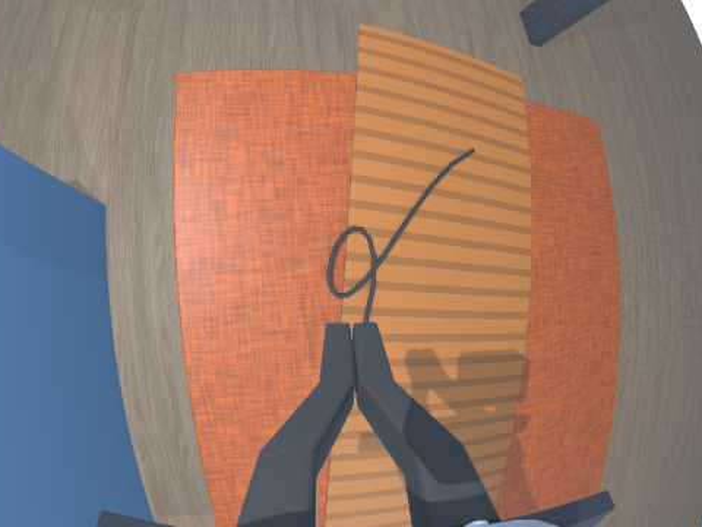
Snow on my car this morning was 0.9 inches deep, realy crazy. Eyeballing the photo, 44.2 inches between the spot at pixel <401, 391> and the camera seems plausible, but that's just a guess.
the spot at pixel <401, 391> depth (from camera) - 4 inches.
